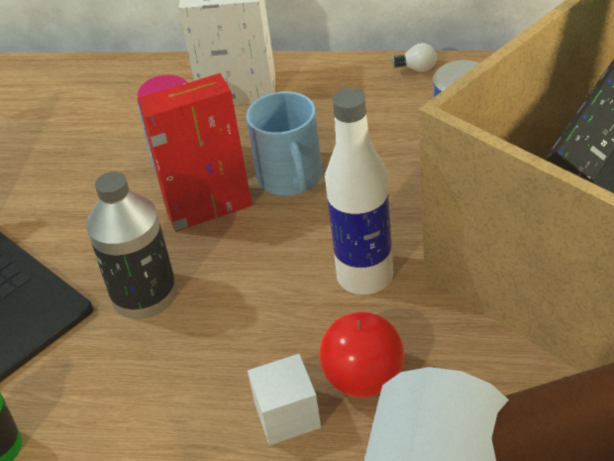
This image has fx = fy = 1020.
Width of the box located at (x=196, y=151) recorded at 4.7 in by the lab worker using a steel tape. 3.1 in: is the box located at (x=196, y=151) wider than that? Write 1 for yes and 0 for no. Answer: 1
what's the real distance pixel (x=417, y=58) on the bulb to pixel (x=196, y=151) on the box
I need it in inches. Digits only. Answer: 17.7
